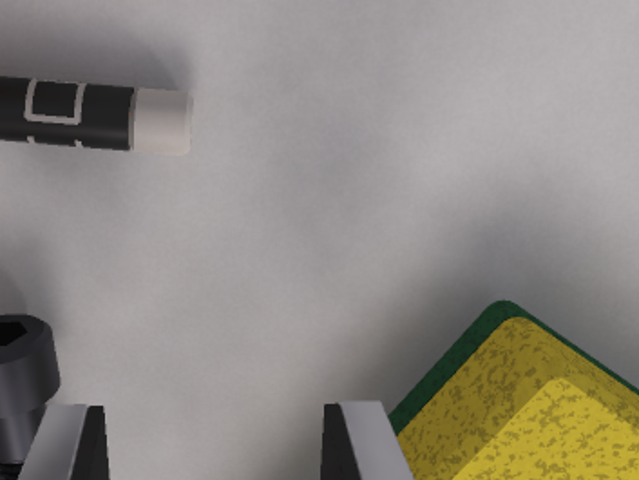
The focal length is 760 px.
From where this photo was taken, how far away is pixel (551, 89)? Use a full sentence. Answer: Pixel (551, 89) has a depth from the camera of 13.4 centimetres.
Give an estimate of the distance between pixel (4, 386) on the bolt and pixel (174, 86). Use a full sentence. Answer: Taking depth into account, pixel (4, 386) on the bolt and pixel (174, 86) are 5.8 centimetres apart.
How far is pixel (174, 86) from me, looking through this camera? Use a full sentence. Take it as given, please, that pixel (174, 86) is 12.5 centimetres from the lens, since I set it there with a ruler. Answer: The camera sees pixel (174, 86) at a depth of 12.5 centimetres.
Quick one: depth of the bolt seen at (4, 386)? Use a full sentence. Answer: The camera is separated from the bolt seen at (4, 386) by 12 centimetres.
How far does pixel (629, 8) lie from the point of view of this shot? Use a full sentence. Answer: The range from the camera to pixel (629, 8) is 13.1 centimetres.
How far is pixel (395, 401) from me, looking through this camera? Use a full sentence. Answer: Pixel (395, 401) sits 15.2 centimetres from the camera.
